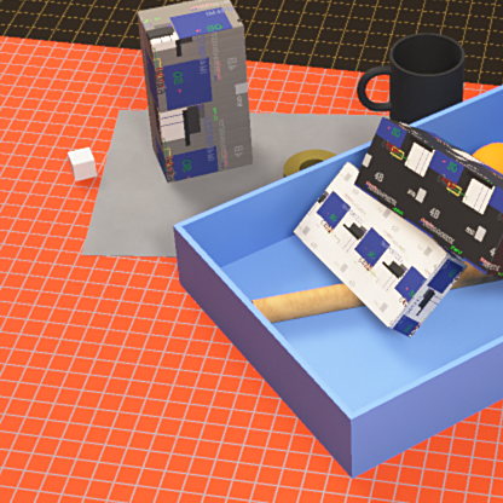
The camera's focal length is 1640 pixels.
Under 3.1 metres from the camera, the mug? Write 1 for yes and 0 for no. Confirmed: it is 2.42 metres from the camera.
1
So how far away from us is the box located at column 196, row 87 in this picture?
2.31 metres
